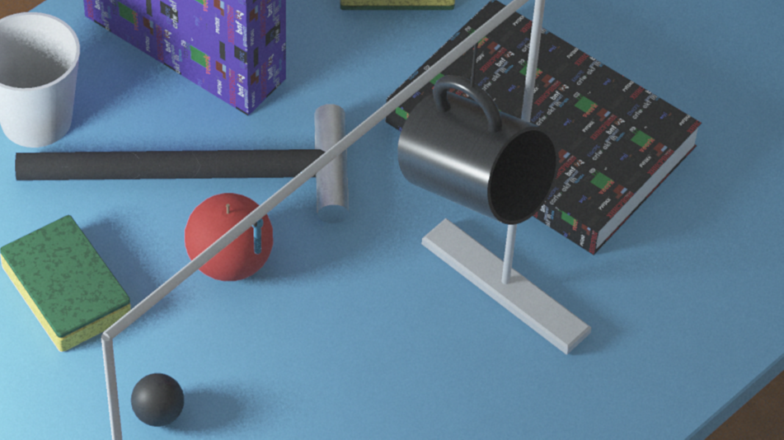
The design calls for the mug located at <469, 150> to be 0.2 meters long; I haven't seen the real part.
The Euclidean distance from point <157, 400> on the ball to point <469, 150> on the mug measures 0.3 meters.
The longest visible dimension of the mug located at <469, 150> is 0.1 meters.
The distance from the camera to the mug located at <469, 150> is 1.7 meters.
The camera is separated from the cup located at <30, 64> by 2.1 meters.
